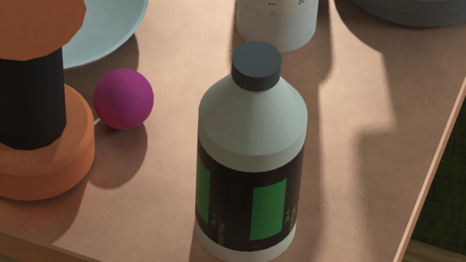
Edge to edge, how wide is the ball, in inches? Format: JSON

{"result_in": 1.7}

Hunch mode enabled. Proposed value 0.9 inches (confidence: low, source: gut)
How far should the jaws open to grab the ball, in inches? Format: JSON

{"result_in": 1.7}

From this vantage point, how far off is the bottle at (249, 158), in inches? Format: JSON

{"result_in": 40.9}

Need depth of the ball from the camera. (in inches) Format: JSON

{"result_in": 45.8}

